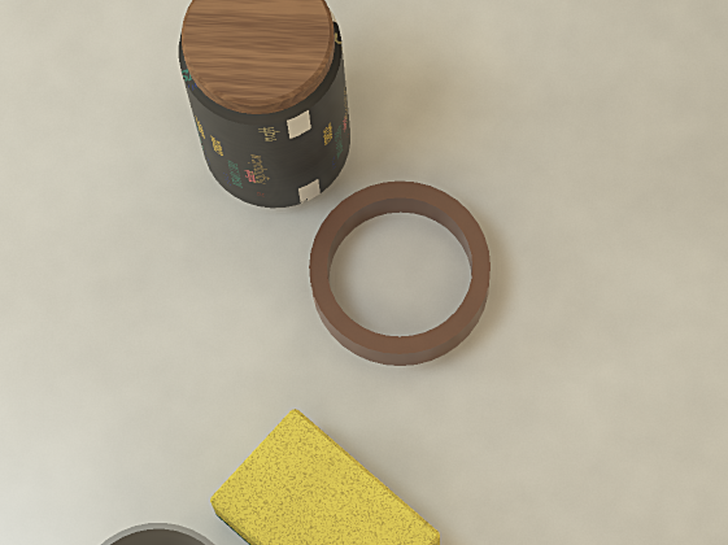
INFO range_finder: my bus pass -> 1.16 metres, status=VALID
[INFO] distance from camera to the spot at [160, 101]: 1.26 metres
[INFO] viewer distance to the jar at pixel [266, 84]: 1.1 metres
